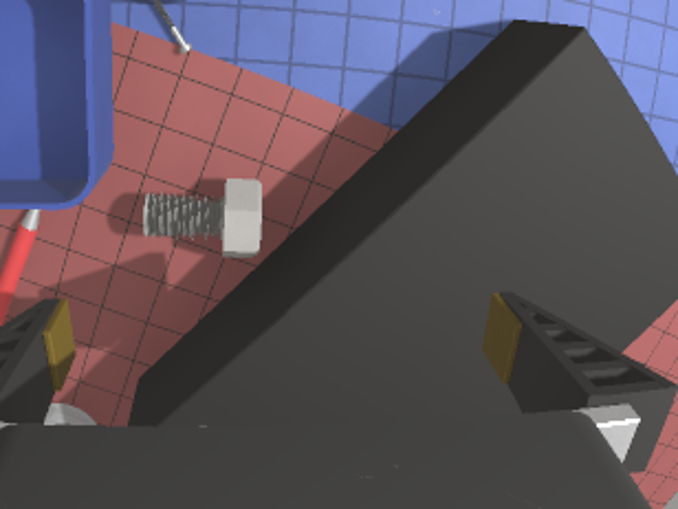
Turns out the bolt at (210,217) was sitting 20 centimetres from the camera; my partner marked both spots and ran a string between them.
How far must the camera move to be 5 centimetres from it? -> Going by the figure you gave, it's 15 centimetres.
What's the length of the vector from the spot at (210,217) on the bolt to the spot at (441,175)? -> 7.6 centimetres
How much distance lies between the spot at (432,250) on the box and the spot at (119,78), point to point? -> It comes to 11.5 centimetres.
